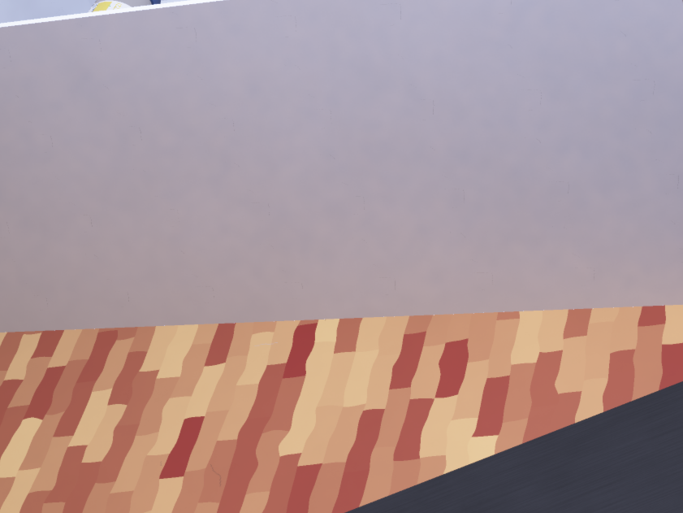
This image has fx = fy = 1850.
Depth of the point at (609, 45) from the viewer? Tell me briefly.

Along the camera's viewing axis, the point at (609, 45) is 90.8 centimetres out.

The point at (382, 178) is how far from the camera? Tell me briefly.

The depth of the point at (382, 178) is 100.8 centimetres.

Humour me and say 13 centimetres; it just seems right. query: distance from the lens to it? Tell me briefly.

The z-distance from the camera to the point at (382, 178) is 100.8 centimetres.

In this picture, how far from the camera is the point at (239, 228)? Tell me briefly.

The point at (239, 228) sits 106.6 centimetres from the camera.

